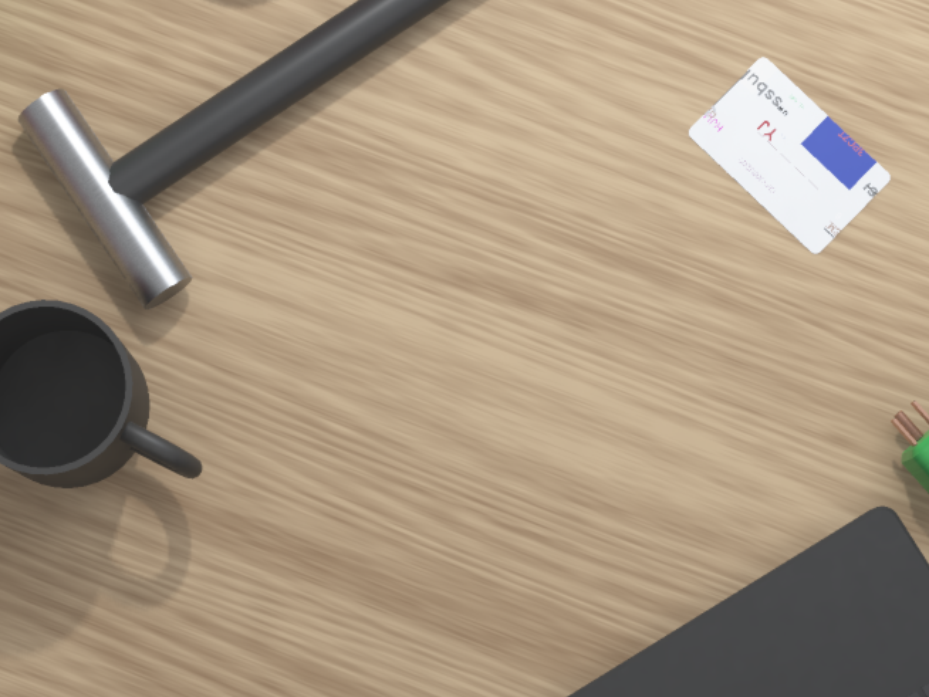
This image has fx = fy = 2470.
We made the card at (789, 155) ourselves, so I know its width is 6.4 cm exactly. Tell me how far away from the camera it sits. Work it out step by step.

Actual size: about 6.4 cm (given)
Opposite edges: (752, 194), (827, 115)
Size in the image = sqrt((827 - 752)^2 + (194 - 115)^2) = 109 px
Distance = focal length * actual size / size in the image = 2470 * 6.4 / 109 = 145.0 cm
